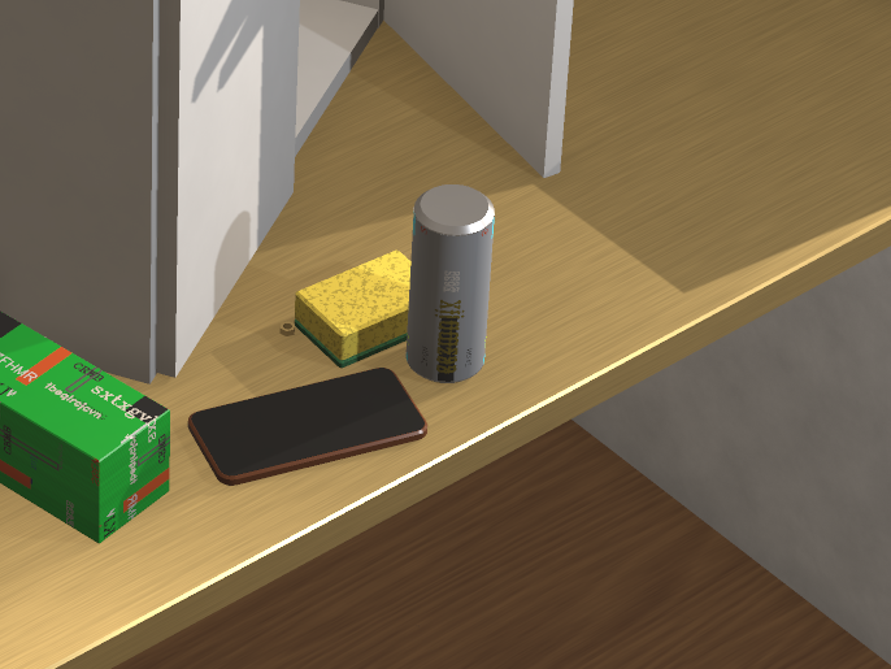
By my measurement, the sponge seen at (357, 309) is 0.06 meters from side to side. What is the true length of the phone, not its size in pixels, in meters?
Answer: The span of the phone along its longest direction is 0.12 meters.
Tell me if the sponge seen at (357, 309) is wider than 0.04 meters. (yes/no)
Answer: Yes.
